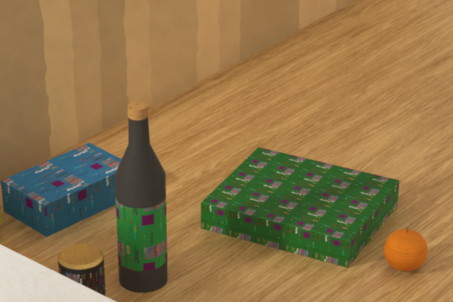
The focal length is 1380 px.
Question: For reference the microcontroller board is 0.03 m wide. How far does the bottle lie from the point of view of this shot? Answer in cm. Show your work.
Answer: Physical size ≈ 7.4 cm
Opposite edges: (116, 197), (165, 196)
Apparent size = √((165 - 116)² + (197 - 196)²) = 49 px
Distance = focal length · physical size / apparent size = 1380 · 7.4 / 49 = 208.4 cm
